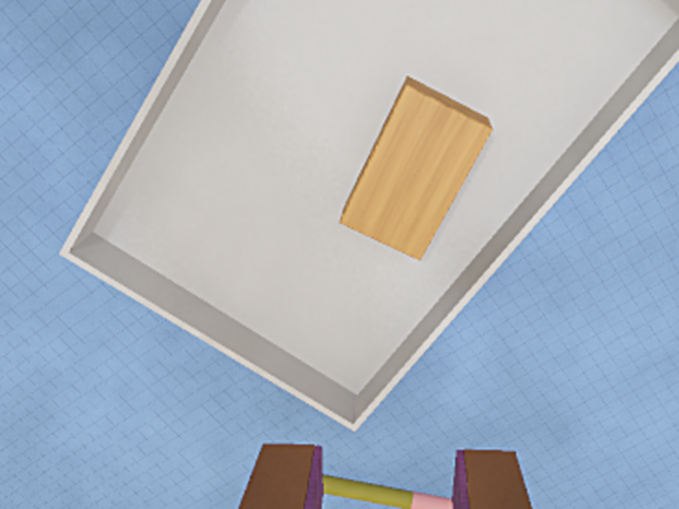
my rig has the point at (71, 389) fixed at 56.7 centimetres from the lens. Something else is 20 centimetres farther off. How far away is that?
76.7 centimetres
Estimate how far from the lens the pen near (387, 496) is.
Approx. 56.1 centimetres
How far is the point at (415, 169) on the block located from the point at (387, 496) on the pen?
Approx. 28 centimetres
